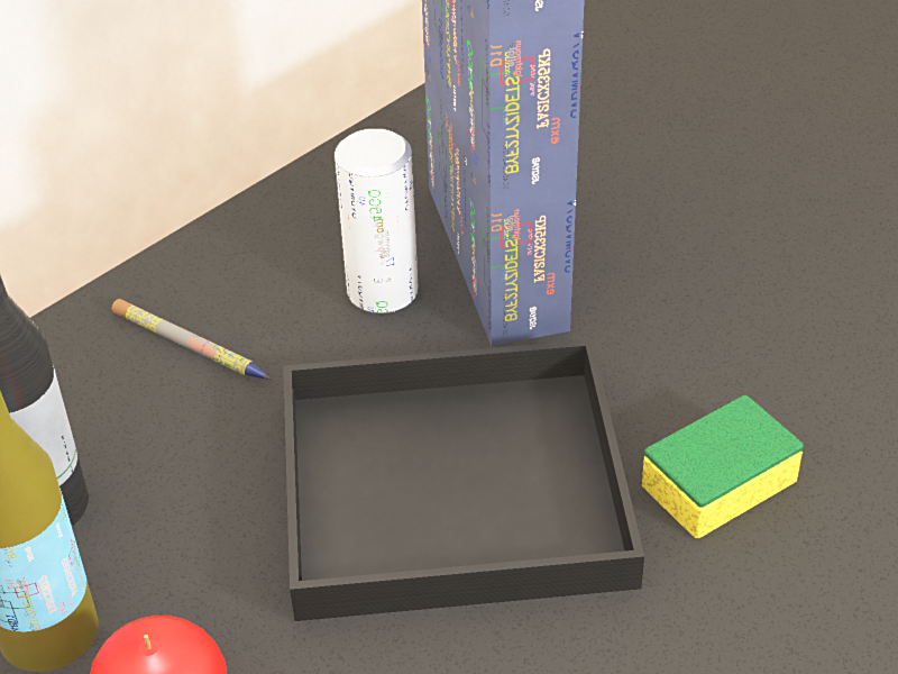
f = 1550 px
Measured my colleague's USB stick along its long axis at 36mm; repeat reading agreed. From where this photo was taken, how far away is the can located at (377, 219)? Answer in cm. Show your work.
Physical size ≈ 13.9 cm
Edges: (371, 129), (382, 313)
Size in pixels = sqrt((382 - 371)^2 + (313 - 129)^2) = 184 px
Depth = focal length * physical size / size in pixels = 1550 * 13.9 / 184 = 117.1 cm
